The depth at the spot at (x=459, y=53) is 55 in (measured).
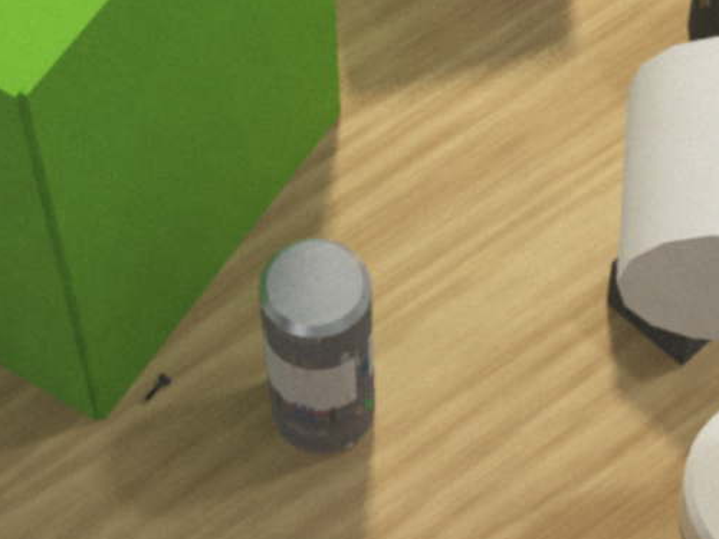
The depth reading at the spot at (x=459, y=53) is 55 in.
